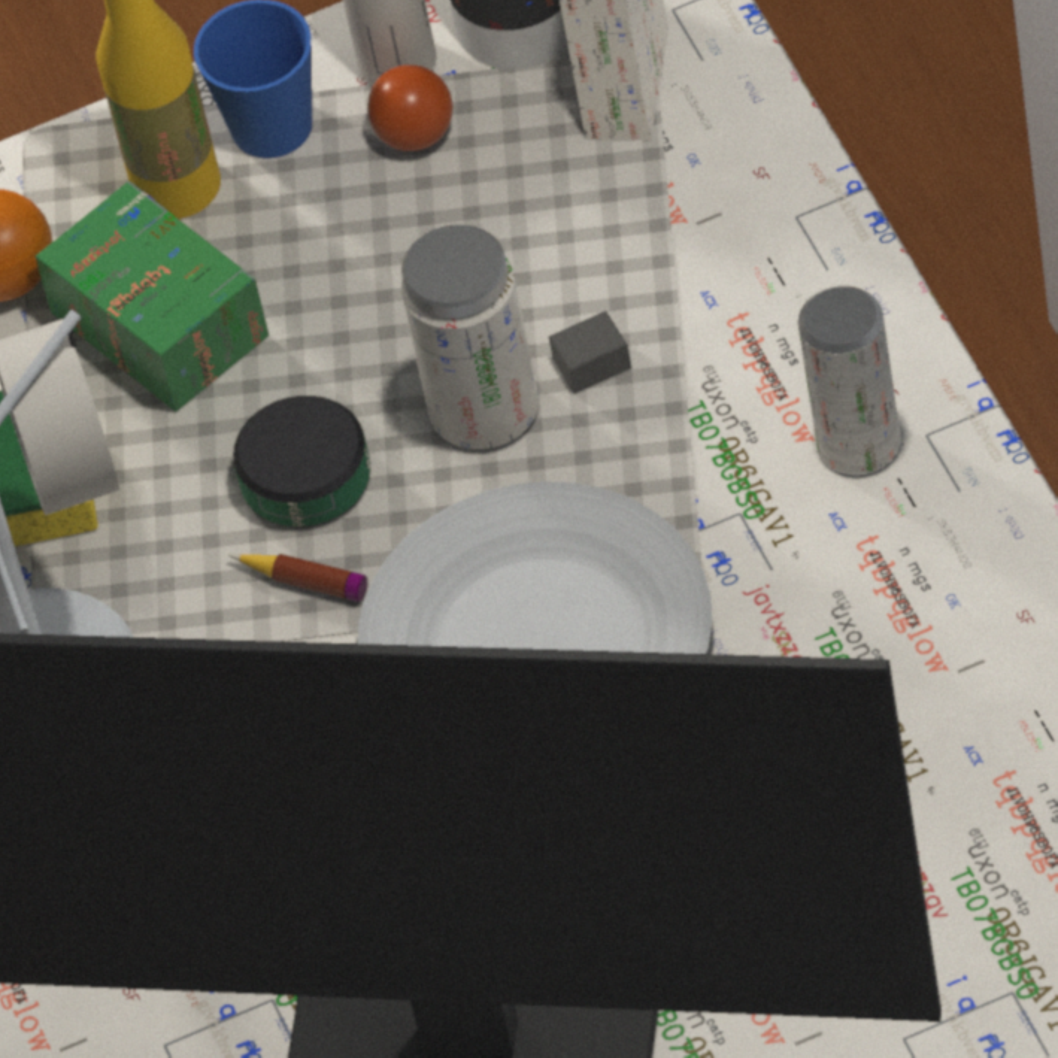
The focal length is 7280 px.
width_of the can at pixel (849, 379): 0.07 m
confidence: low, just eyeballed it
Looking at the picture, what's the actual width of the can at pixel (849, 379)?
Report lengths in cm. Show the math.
Depth ≈ 451.2 cm
Edge pixels: (808, 386), (892, 374)
Apparent size = sqrt((892 - 808)^2 + (386 - 374)^2) = 85 px
Physical size = depth * apparent size / focal length = 451.2 * 85 / 7280 = 5.3 cm
